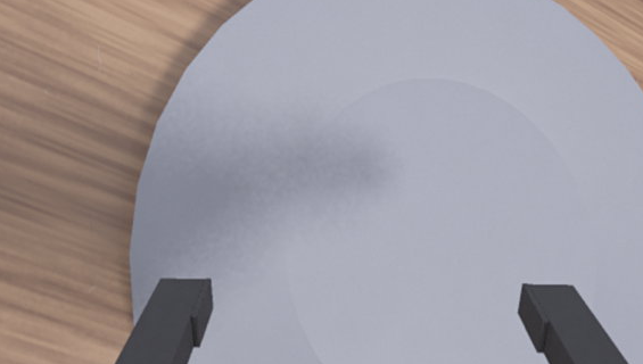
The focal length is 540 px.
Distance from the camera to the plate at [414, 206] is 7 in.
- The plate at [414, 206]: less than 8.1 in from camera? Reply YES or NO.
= YES.
